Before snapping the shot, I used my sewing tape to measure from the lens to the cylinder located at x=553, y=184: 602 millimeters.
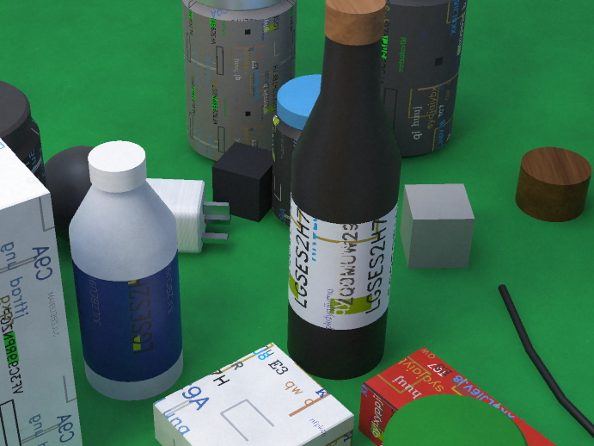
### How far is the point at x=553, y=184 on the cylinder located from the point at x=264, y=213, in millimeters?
156

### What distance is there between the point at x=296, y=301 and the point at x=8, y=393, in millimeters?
138

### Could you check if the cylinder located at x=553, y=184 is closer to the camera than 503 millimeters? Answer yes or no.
no

